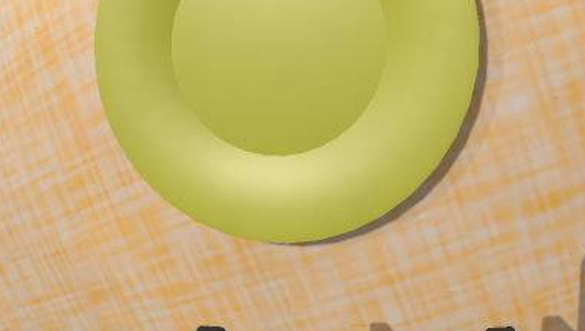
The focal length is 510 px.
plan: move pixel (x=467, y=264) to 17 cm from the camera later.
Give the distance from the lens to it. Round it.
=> Approx. 24 cm
